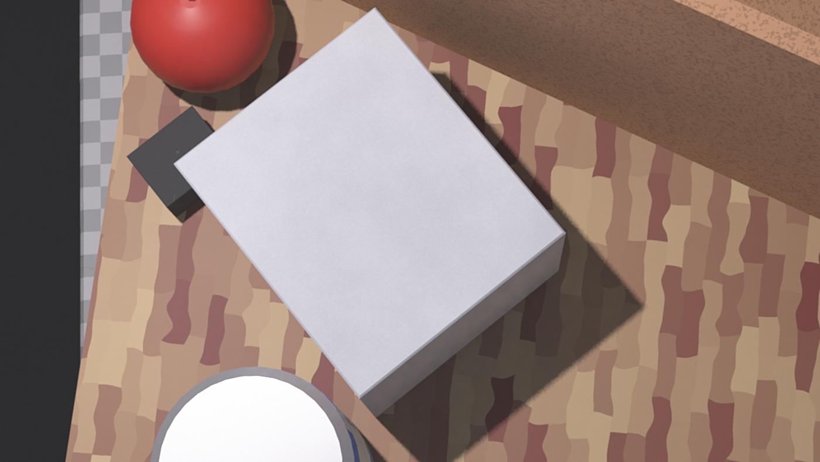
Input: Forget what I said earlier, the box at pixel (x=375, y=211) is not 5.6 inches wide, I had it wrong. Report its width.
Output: 3.9 inches.
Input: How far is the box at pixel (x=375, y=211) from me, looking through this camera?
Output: 24.3 inches.
